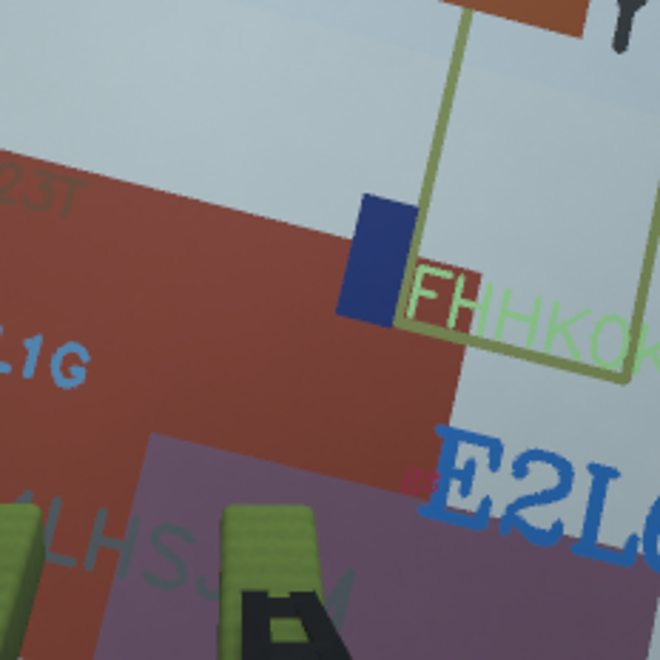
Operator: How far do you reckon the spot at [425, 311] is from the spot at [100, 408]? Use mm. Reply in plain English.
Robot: Straight line: 52 mm.
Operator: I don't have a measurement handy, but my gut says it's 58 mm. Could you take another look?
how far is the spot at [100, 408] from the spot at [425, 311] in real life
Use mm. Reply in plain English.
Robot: ~52 mm
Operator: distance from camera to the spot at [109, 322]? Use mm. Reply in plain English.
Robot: The camera is 156 mm from the spot at [109, 322].
